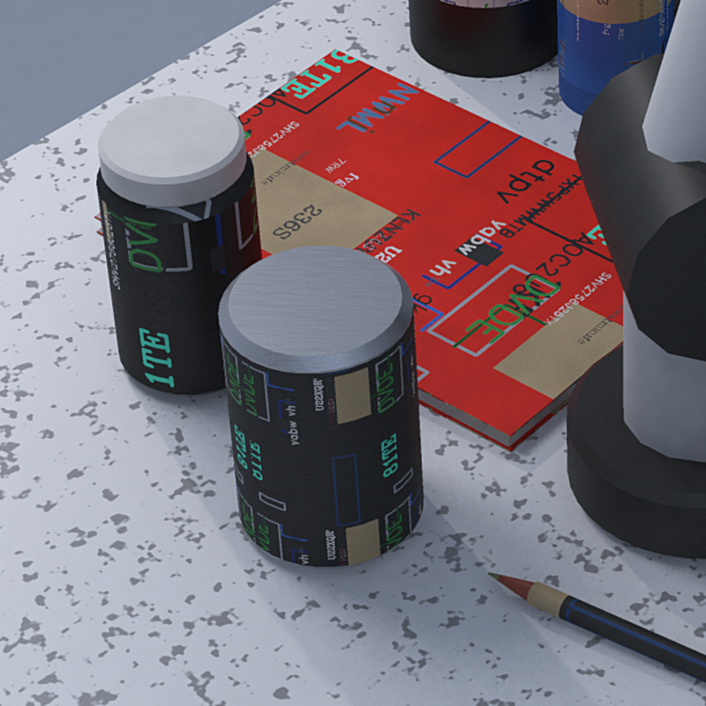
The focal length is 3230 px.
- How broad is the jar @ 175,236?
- I'd estimate 0.06 meters.
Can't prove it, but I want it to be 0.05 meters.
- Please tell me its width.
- Somewhere near 0.06 meters.
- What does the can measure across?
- Somewhere near 0.07 meters.
